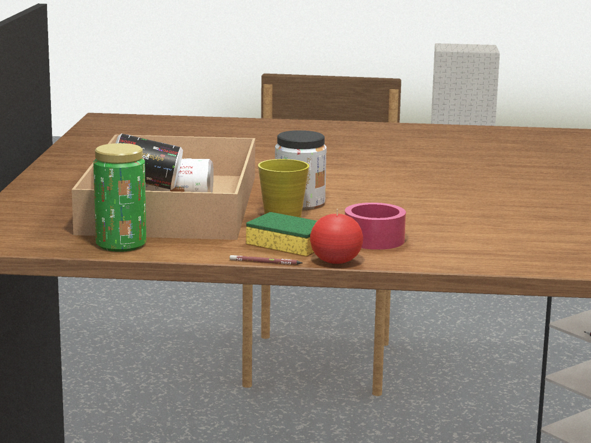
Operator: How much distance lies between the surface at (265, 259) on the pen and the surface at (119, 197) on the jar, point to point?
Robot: That's roughly 0.8 ft.
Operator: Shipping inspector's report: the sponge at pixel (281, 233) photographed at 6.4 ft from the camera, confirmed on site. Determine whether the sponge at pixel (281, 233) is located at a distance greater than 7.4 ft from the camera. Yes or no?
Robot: no
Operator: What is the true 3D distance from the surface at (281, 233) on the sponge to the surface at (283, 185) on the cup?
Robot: Straight line: 0.4 ft.
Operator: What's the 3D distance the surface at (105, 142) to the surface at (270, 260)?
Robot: Straight line: 2.7 ft.
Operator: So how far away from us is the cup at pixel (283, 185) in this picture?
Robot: 6.8 ft from the camera.
